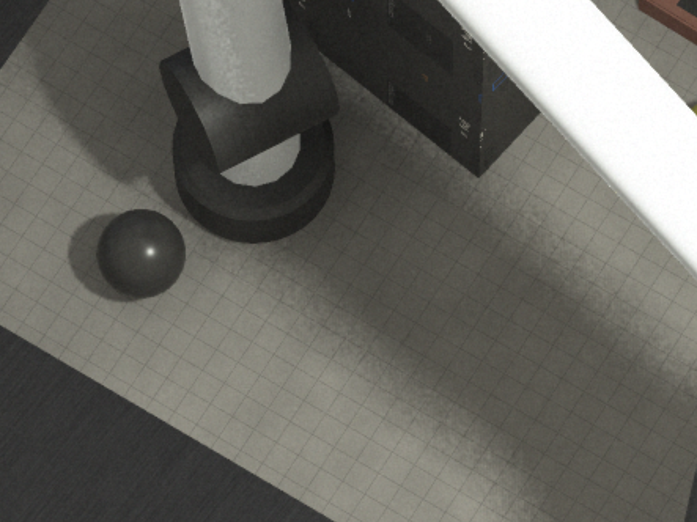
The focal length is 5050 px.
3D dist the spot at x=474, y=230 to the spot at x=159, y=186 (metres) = 0.14
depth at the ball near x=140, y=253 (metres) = 2.22
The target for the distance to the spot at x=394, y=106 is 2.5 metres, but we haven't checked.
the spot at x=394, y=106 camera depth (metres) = 2.28
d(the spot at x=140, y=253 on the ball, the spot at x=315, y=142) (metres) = 0.09
